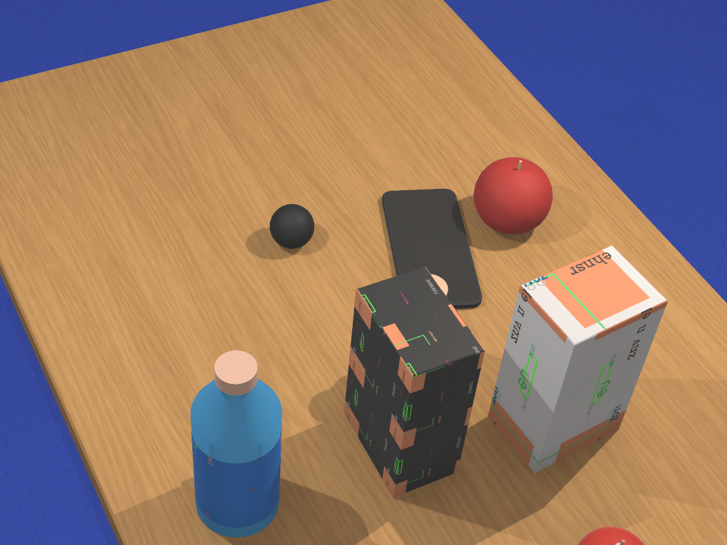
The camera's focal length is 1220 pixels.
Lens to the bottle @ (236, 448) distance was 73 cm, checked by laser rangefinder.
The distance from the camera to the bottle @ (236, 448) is 73 cm.
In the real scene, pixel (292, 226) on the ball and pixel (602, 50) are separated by 167 cm, point to point.
